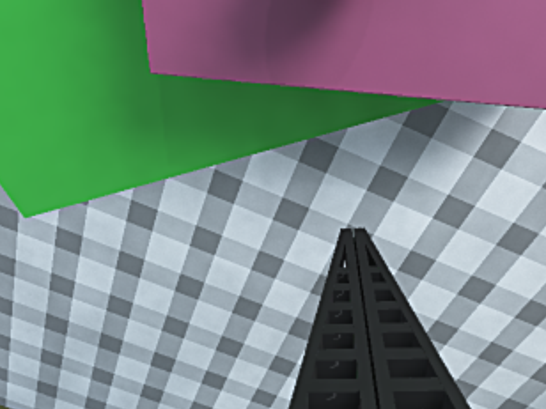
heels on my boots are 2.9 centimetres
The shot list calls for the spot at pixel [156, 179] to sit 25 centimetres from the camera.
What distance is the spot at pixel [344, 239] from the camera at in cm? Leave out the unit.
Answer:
14.4
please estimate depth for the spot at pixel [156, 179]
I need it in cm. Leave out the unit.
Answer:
27.2
